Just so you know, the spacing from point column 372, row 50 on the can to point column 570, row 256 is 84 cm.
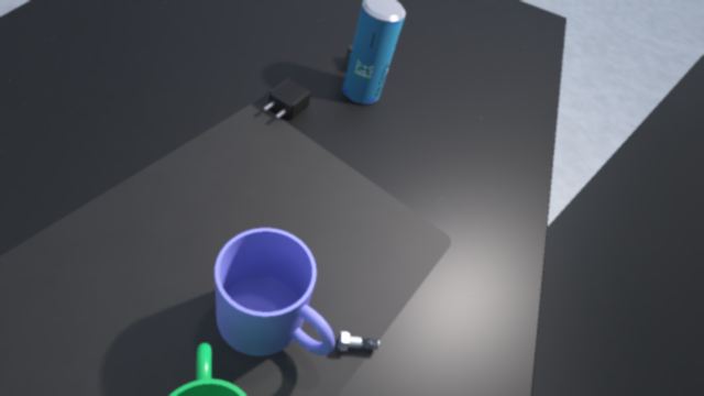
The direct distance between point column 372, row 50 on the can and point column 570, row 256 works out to 84 cm.
